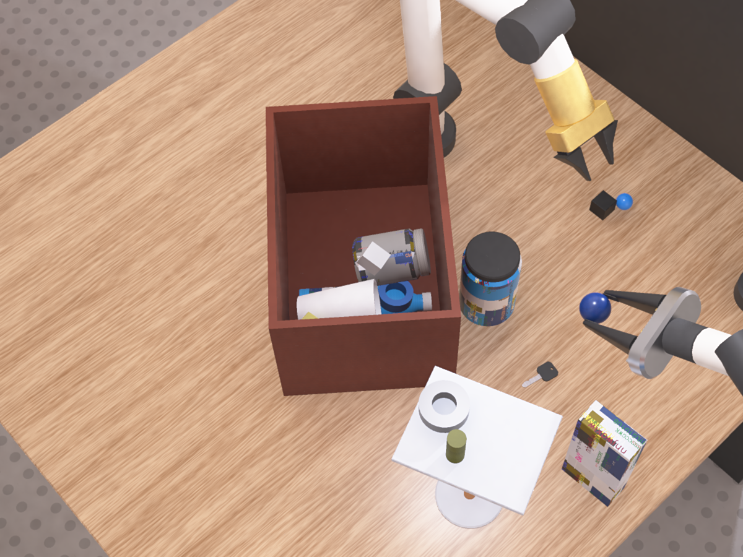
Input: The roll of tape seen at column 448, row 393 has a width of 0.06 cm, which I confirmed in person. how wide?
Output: Roughly 0.06 meters. The 0.06 cm figure must have the wrong number or unit.
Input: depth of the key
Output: Approx. 1.72 meters.
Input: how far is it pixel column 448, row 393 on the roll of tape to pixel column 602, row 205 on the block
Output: Approx. 0.54 meters.
